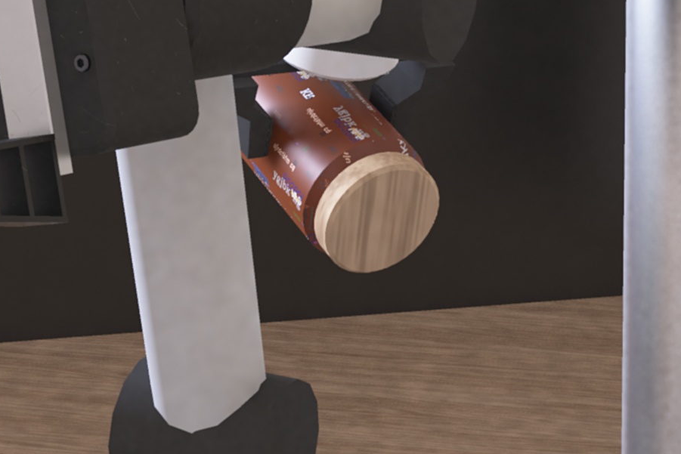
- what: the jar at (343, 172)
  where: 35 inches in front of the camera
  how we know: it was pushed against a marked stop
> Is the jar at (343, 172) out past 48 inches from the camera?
No
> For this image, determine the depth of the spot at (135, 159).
About 25 inches
